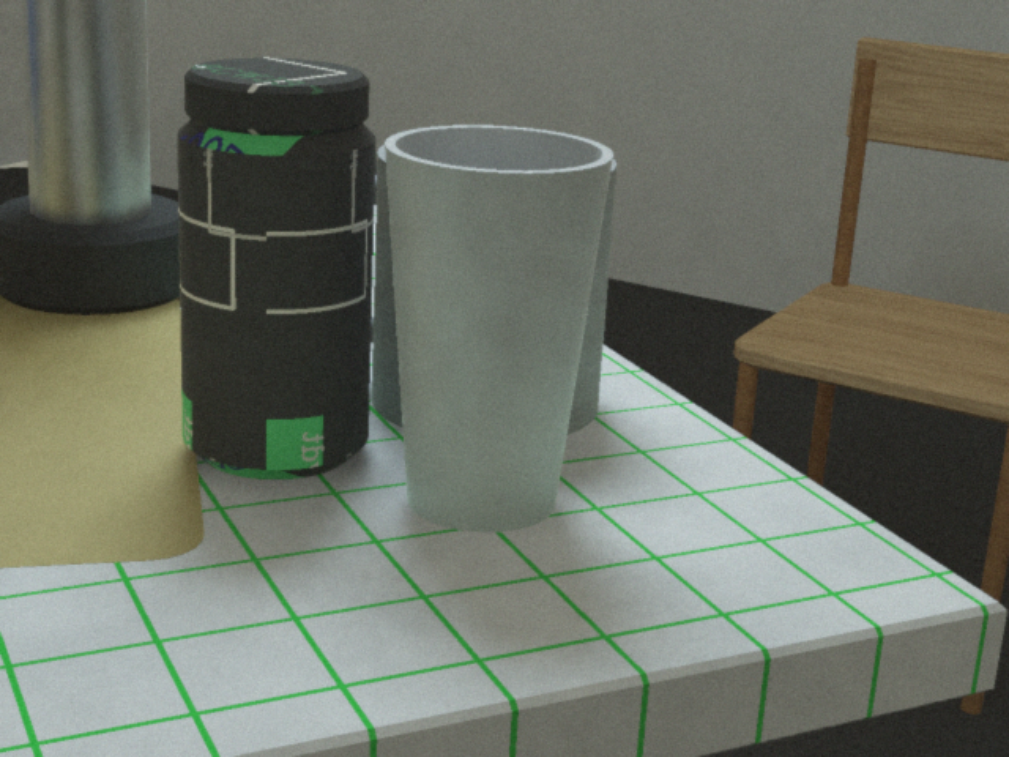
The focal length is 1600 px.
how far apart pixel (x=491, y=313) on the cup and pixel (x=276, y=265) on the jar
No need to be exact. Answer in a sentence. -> It's about 7 centimetres.
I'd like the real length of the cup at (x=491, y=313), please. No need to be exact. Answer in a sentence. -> I'd put the cup at (x=491, y=313) at 13 centimetres.
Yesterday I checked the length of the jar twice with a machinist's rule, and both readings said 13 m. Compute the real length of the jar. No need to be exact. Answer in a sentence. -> That 13 m doesn't fit this picture. I'd estimate 13 centimetres.
